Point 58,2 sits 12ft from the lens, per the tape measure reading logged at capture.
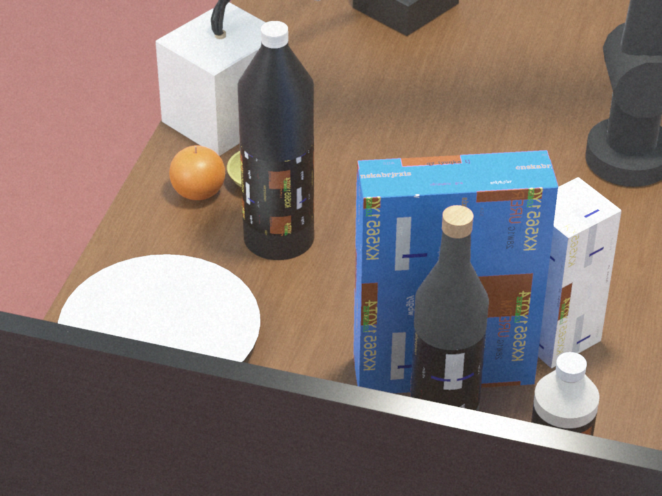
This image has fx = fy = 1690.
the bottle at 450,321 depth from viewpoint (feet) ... 6
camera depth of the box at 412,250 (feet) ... 6
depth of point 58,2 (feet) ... 12
